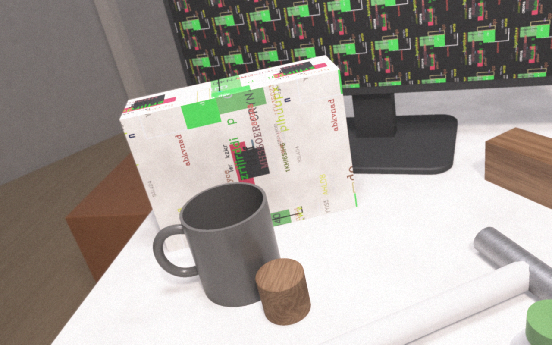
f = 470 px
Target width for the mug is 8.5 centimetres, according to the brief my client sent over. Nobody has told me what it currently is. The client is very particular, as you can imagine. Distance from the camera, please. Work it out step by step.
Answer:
Actual size ≈ 9.6 cm
Opposite edges: (181, 208), (265, 263)
Size in pixels = sqrt((265 - 181)^2 + (263 - 208)^2) = 100 px
Distance = focal length * actual size / size in pixels = 470 * 9.6 / 100 = 45.1 cm
